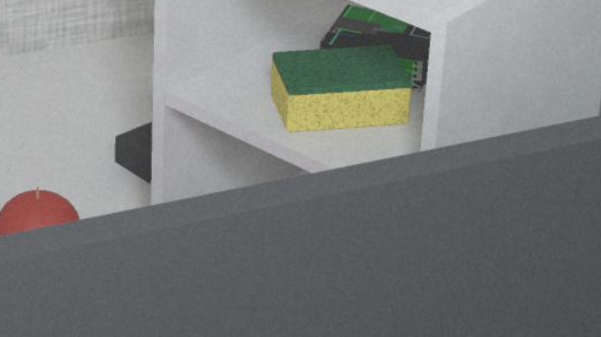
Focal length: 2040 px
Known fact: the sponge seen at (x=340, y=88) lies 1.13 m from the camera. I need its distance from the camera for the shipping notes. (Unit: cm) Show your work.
Distance: about 113.0 cm (your figure)
No estimate is needed, so the answer is 113.0 cm.
